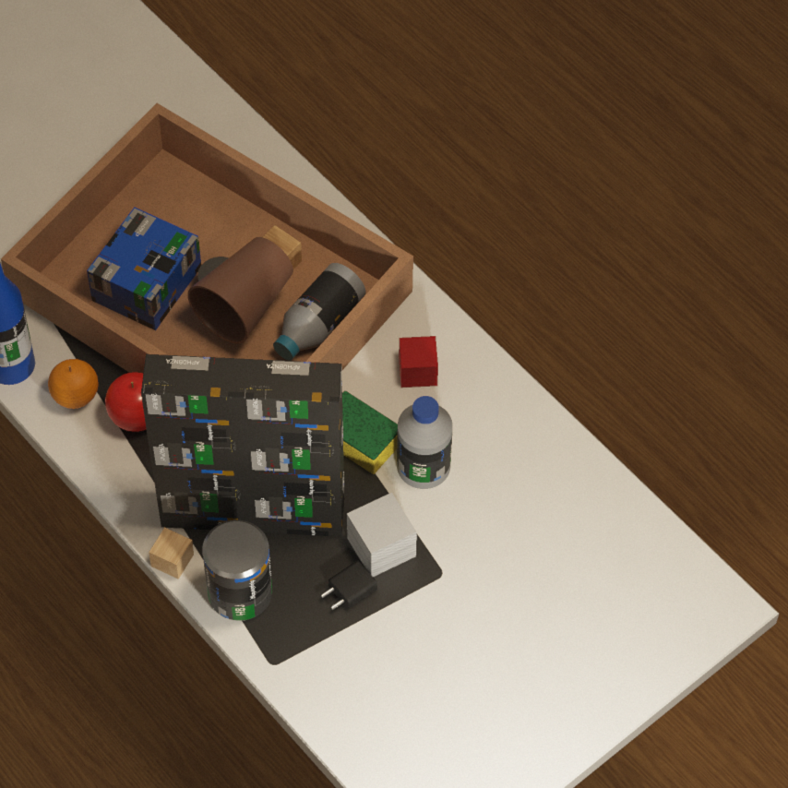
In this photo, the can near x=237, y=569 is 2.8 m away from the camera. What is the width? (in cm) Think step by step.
Depth ≈ 280.0 cm, as given
Opposite edges: (205, 573), (269, 567)
Size in pixels = √((269 - 205)² + (573 - 567)²) = 64 px
Focal length ≈ 2430 px
Real size = depth × size in pixels / focal length = 280.0 × 64 / 2430 = 7.4 cm
